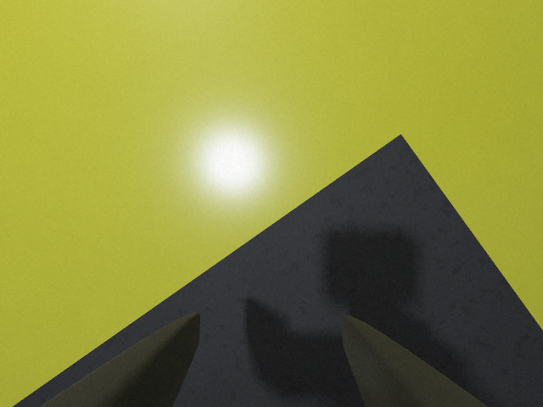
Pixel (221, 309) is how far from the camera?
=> 21.5 centimetres
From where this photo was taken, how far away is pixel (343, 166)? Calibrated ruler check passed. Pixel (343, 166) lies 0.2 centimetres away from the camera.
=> 0.2 centimetres can't be right. It looks like about 21.2 centimetres.
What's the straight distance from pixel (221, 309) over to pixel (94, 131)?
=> 16 centimetres
